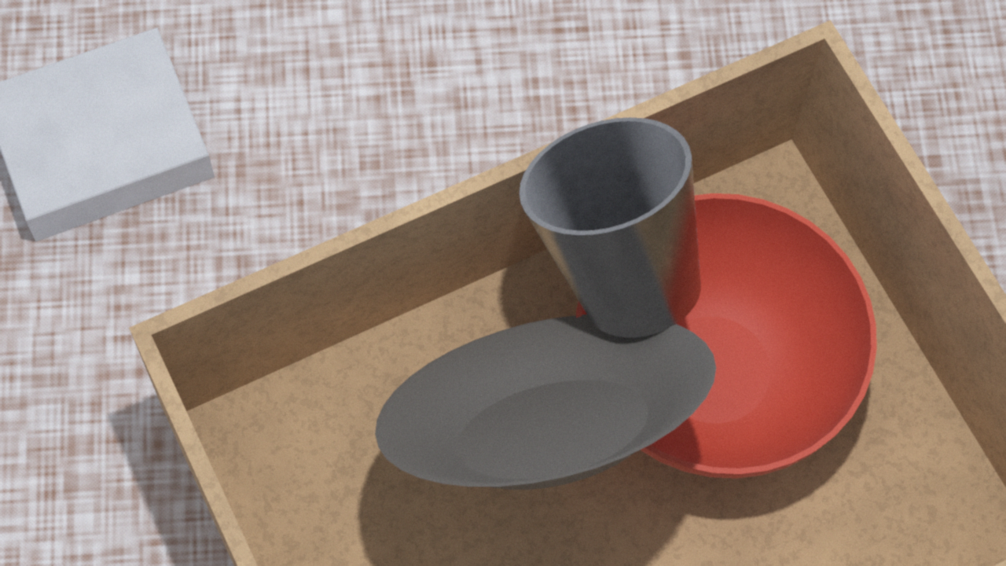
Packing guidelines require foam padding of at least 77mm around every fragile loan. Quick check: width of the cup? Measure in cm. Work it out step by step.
Depth ≈ 98.8 cm
Endpoints: (538, 234), (696, 222)
Apparent size = √((696 − 538)² + (234 − 222)²) = 158 px
Focal length ≈ 2020 px
Real size = depth × apparent size / focal length = 98.8 × 158 / 2020 = 7.7 cm
